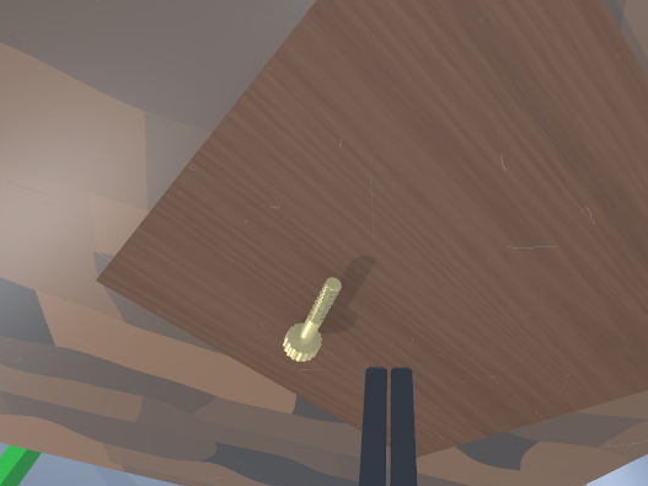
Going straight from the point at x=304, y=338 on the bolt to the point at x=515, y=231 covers 11.7cm.
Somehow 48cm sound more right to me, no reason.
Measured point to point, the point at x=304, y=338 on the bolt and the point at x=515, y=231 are 11.7cm apart.
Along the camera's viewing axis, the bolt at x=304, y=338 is 21.3cm out.
